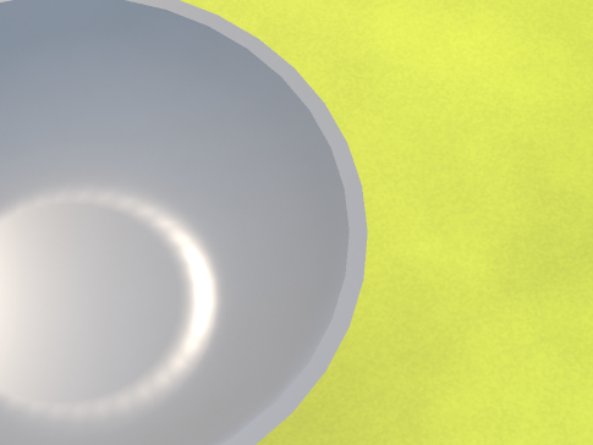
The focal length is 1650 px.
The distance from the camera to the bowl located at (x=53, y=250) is 29.7 centimeters.
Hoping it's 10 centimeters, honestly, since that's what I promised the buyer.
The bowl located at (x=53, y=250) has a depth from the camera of 29.7 centimeters.
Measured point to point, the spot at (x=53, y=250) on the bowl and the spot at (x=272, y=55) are 5.3 centimeters apart.
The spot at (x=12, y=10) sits 29.6 centimeters from the camera.
